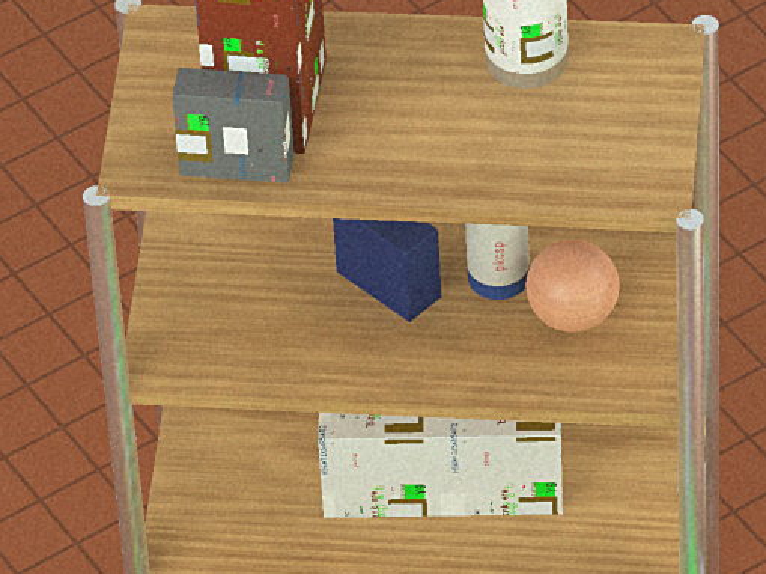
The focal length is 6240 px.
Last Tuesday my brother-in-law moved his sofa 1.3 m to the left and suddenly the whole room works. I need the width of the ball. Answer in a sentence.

The width across the ball works out to 0.06 m.

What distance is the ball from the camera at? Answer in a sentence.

The ball sits 4.45 m from the camera.

